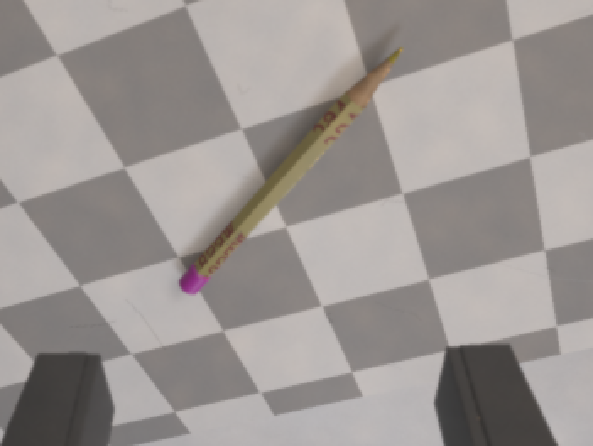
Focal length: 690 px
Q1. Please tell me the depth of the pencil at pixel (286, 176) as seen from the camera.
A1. 195 mm.

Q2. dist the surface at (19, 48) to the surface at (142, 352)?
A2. 119 mm.

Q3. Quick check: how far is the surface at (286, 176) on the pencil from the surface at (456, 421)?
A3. 93 mm.

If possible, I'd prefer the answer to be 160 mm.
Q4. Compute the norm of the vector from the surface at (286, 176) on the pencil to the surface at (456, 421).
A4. 93 mm.

